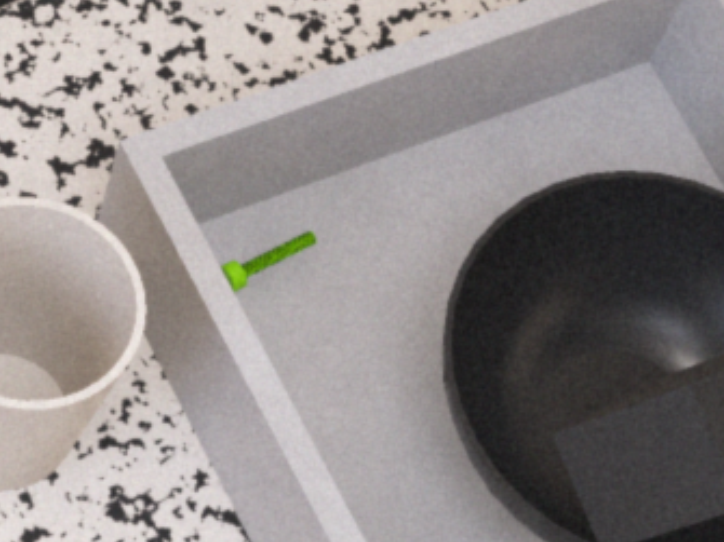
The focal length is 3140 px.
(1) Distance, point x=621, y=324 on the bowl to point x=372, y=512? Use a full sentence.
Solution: From point x=621, y=324 on the bowl to point x=372, y=512 it is 13.1 cm.
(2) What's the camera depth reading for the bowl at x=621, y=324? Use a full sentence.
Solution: Along the camera's viewing axis, the bowl at x=621, y=324 is 122.9 cm out.
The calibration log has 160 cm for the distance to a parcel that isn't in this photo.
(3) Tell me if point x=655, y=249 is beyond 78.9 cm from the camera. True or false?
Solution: true
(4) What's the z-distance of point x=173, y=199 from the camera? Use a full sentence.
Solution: Measured from the camera, point x=173, y=199 is 113.8 cm away.
